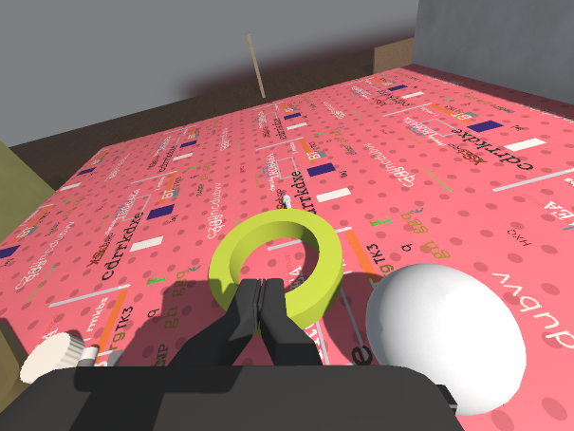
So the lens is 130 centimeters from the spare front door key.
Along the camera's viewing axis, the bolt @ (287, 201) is 26.5 centimeters out.
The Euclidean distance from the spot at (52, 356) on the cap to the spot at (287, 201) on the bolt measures 23.1 centimeters.
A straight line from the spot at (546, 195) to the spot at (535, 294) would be 11.3 centimeters long.
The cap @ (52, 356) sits 17.5 centimeters from the camera.
